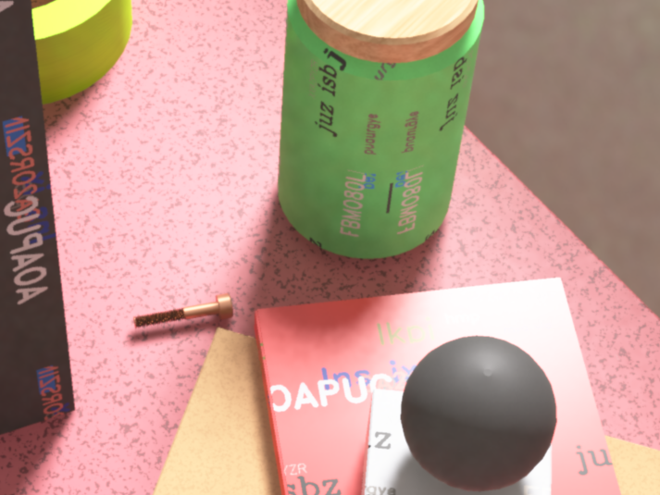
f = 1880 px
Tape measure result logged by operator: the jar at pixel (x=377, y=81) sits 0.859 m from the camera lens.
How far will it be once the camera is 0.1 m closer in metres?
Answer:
0.759 m
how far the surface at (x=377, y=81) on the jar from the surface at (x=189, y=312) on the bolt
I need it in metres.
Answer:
About 0.166 m
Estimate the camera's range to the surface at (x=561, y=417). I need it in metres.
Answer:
About 0.866 m
